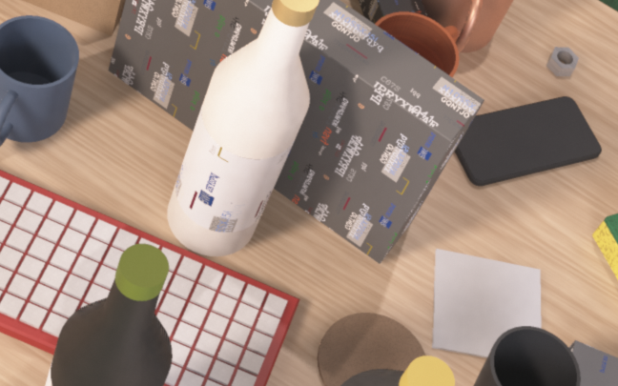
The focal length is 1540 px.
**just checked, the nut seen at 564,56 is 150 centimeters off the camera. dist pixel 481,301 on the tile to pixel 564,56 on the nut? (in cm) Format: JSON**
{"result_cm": 30.2}

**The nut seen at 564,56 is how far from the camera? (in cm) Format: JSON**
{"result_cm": 150}

